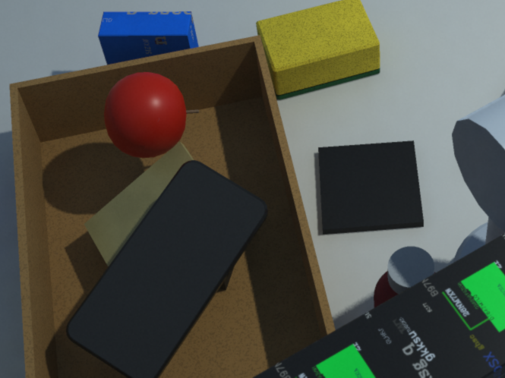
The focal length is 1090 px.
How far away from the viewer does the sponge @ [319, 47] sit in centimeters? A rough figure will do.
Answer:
I'd estimate 93 cm.
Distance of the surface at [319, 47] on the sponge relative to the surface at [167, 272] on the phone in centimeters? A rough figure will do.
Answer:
Close to 26 cm.
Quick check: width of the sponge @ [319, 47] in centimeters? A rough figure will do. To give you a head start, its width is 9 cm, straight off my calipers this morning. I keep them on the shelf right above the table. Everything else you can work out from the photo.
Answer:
9 cm
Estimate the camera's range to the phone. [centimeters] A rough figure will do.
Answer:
It's 70 cm away.
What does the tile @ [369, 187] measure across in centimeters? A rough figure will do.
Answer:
7 cm
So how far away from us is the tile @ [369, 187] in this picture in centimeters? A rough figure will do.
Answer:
That's 82 cm.
